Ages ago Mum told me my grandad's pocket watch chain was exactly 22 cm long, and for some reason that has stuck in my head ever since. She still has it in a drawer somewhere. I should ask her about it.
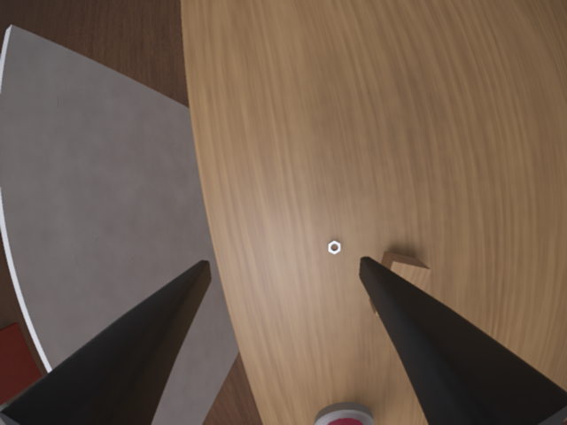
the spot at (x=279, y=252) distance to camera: 32 cm
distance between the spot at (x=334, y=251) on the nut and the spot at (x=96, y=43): 160.4 cm
